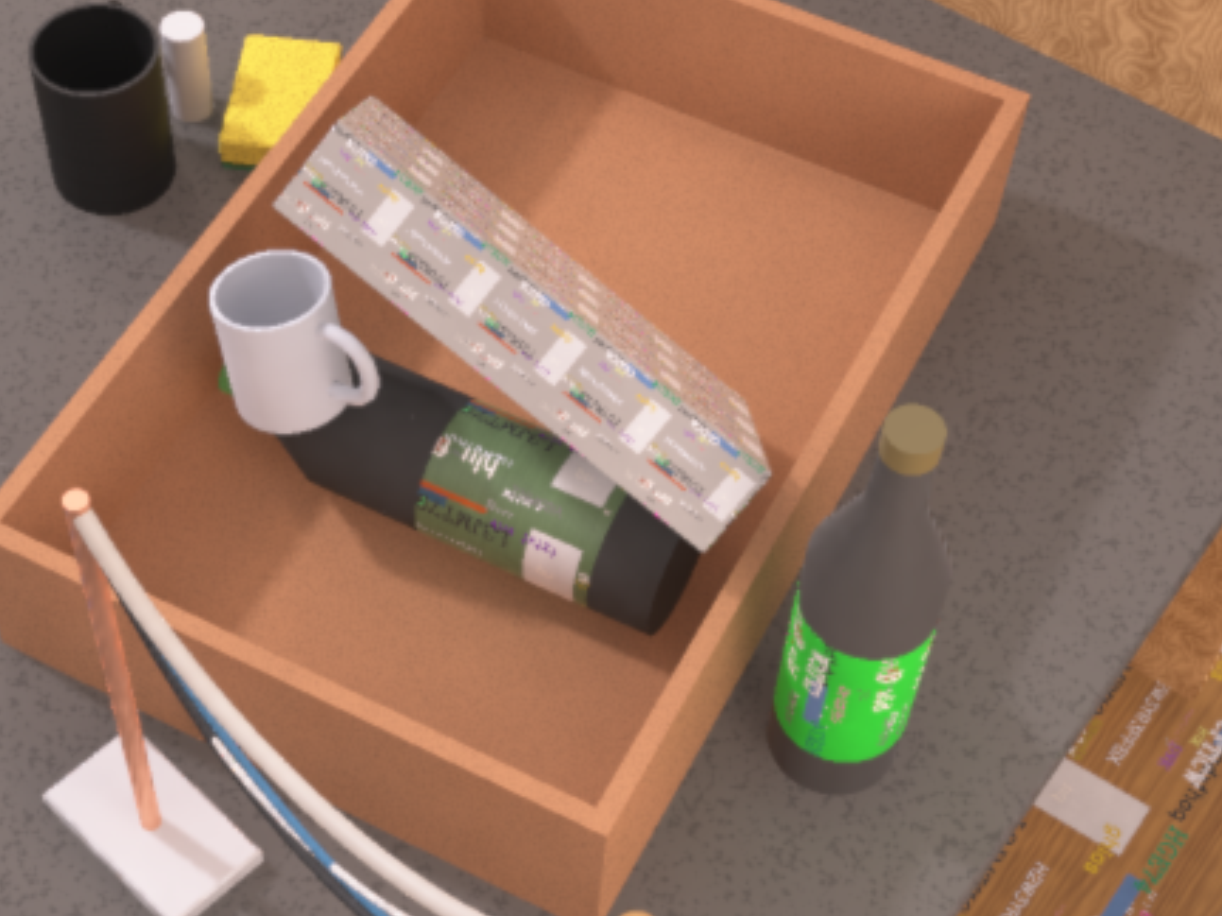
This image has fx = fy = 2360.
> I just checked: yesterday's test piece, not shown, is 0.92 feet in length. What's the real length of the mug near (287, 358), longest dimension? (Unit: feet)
0.3 feet
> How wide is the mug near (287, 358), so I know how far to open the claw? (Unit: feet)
0.2 feet
